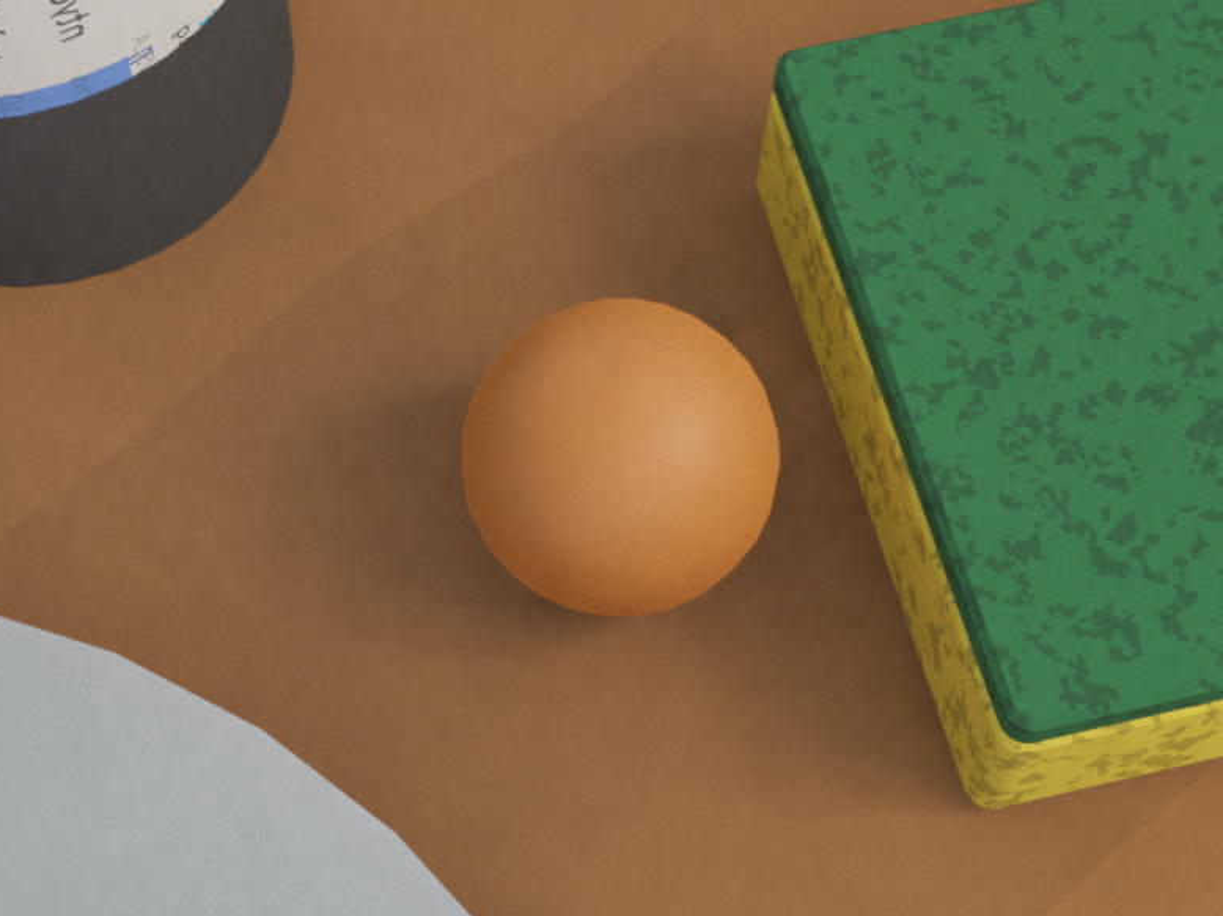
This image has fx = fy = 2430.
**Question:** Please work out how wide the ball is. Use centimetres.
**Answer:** 3.9

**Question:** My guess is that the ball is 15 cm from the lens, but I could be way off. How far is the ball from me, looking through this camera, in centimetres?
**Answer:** 28.5

